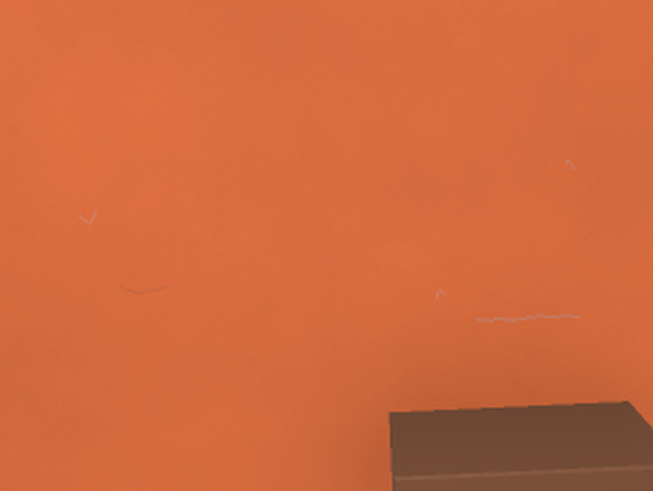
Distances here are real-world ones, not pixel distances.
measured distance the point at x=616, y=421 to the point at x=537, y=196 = 5.2 cm
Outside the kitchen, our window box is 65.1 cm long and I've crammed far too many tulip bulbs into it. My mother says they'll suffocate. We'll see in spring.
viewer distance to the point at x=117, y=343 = 19.7 cm
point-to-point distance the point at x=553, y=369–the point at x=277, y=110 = 8.5 cm
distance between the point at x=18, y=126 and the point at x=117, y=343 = 5.2 cm
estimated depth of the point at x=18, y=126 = 19 cm
